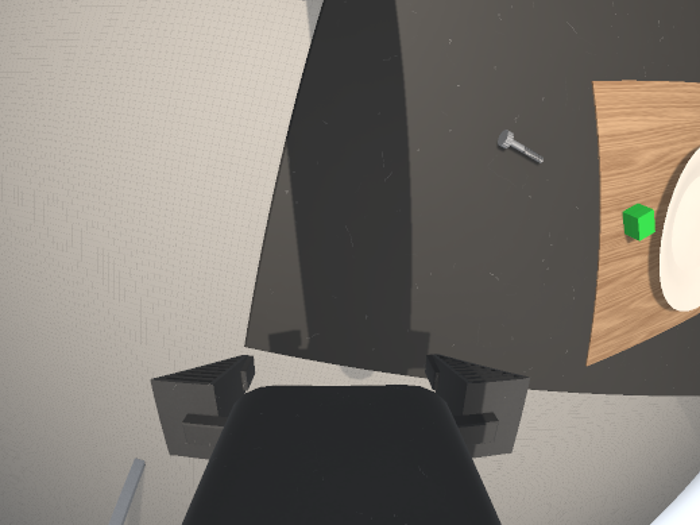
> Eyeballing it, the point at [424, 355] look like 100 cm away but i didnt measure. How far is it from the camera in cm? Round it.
Somewhere near 35 cm.
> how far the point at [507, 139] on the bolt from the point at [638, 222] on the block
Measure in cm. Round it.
Roughly 16 cm in a straight line.
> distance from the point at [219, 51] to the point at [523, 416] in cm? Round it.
Estimated: 199 cm.
